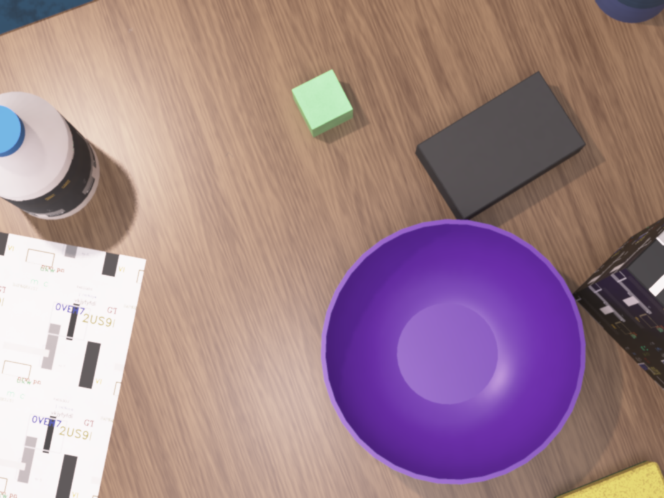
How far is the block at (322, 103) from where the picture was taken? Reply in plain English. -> It's roughly 104.7 cm from the lens.
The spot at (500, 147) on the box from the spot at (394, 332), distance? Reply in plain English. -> I'd say 15 cm.
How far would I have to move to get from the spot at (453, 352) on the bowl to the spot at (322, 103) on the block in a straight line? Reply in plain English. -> 19.8 cm
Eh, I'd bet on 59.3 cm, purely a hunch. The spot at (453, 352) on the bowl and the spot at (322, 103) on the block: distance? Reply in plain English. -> About 19.8 cm.
